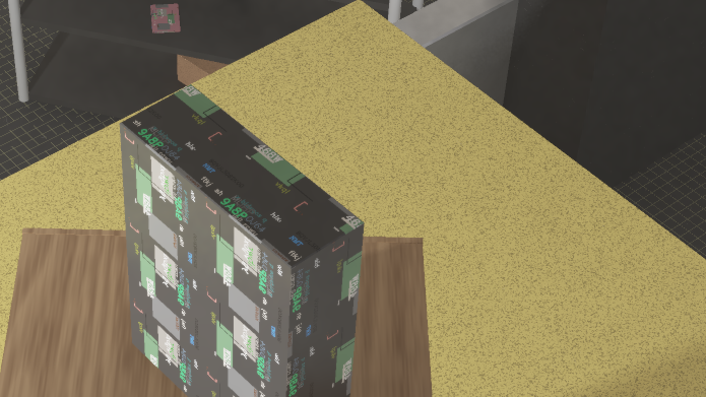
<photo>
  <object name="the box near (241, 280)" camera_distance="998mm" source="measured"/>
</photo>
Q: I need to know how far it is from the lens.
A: 998mm
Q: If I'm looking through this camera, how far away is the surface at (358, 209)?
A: 2003mm
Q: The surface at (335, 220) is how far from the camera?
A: 973mm
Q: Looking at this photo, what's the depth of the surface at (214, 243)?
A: 1001mm
